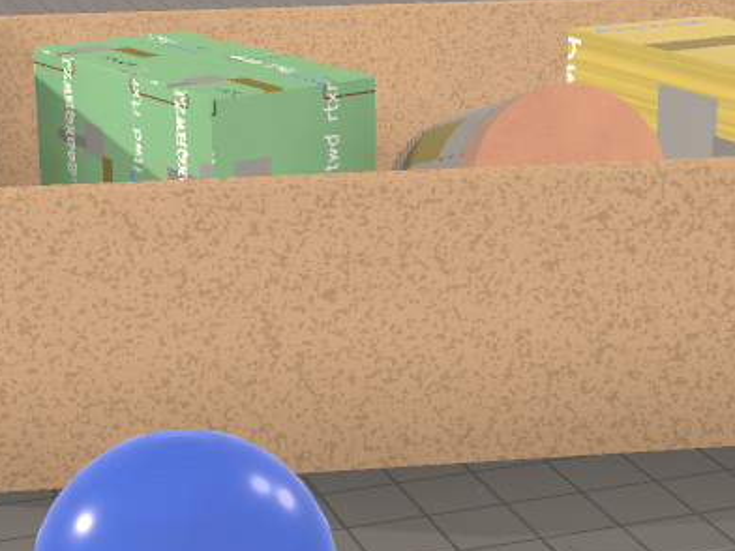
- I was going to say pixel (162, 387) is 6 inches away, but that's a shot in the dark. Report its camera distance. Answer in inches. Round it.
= 17
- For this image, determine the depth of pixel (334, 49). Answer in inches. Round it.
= 28
